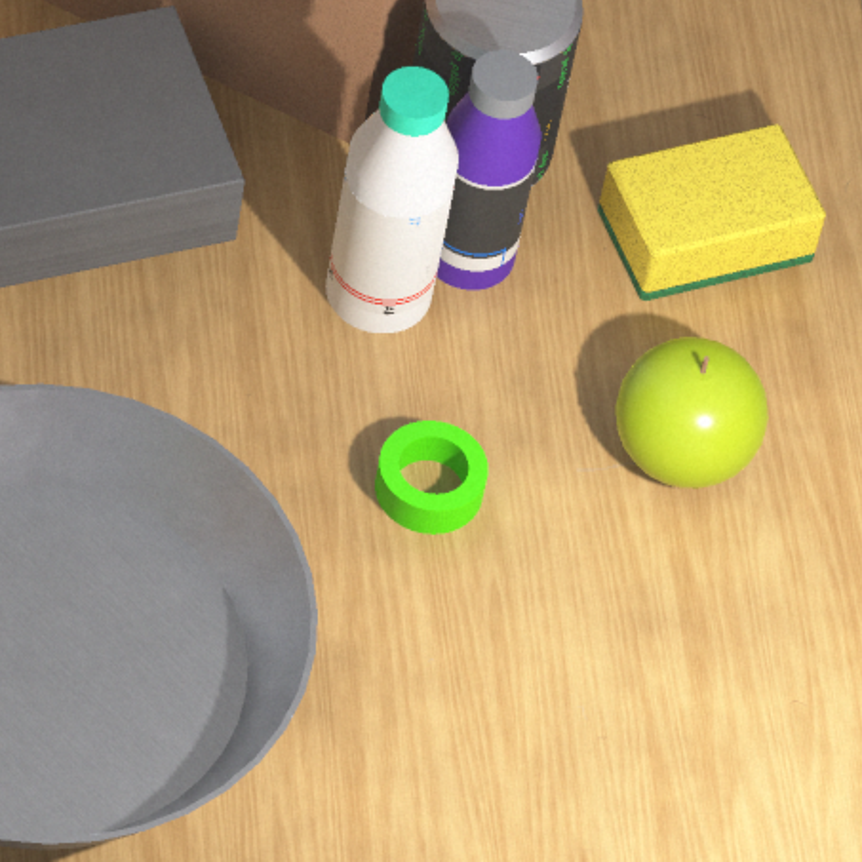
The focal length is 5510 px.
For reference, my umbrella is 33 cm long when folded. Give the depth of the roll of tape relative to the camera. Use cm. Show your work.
Real size ≈ 4.8 cm
Opposite edges: (379, 467), (484, 488)
Size in the image = sqrt((484 - 379)^2 + (488 - 467)^2) = 107 px
Depth = focal length * real size / size in the image = 5510 * 4.8 / 107 = 247.2 cm
